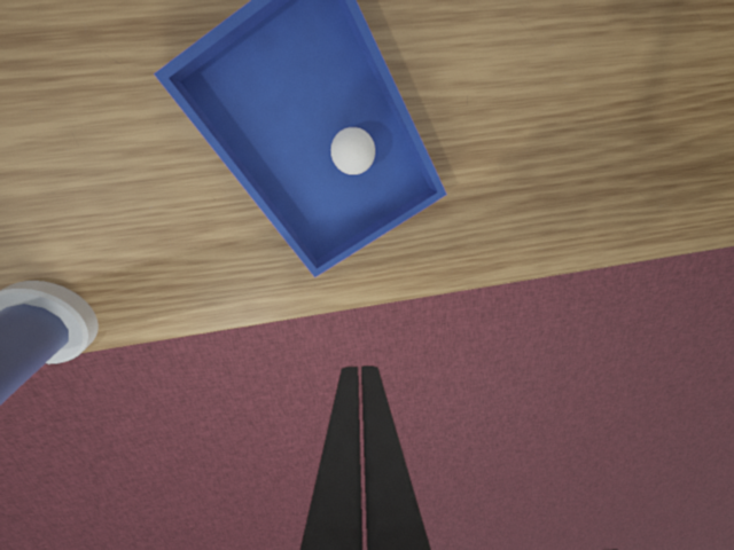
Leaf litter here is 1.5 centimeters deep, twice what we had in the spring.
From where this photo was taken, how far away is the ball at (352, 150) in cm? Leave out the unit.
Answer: 26.9
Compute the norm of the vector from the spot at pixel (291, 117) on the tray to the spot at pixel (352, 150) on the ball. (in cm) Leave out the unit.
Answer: 6.9
